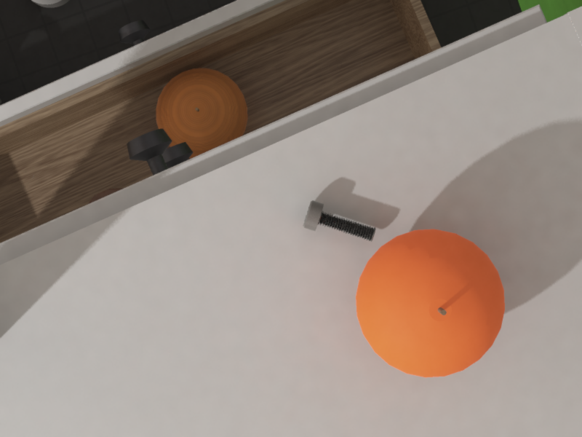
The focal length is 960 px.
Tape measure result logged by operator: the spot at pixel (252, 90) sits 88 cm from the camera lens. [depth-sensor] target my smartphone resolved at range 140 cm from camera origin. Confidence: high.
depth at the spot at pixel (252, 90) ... 88 cm
